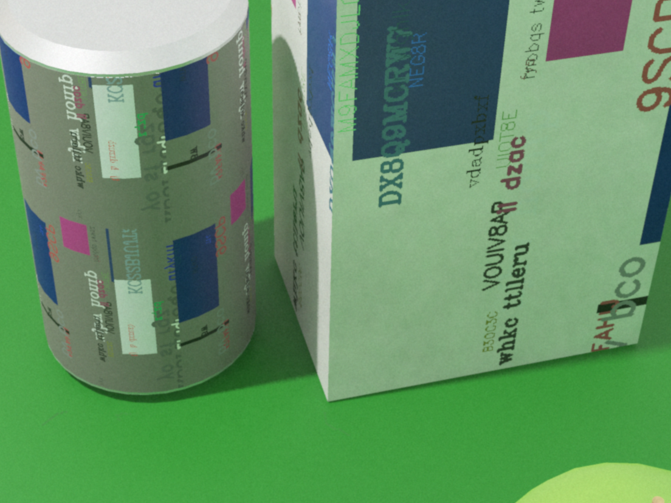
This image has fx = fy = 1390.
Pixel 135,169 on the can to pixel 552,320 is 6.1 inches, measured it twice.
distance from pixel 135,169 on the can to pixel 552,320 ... 6.1 inches
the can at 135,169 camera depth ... 15.7 inches
